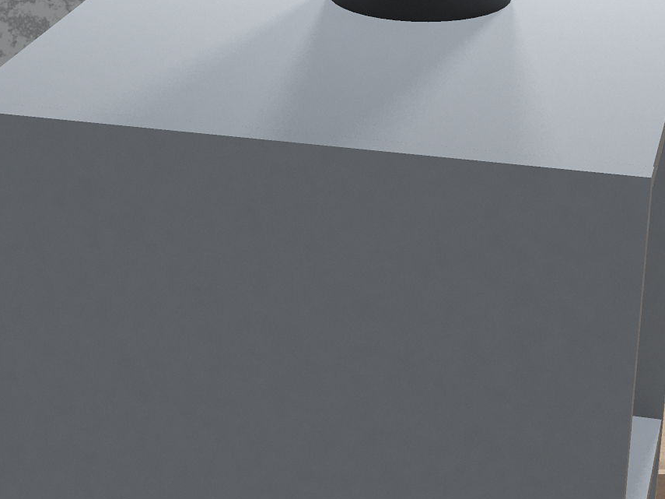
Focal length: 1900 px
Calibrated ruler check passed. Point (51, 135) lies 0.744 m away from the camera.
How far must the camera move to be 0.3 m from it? 0.444 m
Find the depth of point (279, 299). 0.748 m
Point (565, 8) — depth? 0.882 m
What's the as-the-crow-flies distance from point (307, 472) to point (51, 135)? 0.172 m
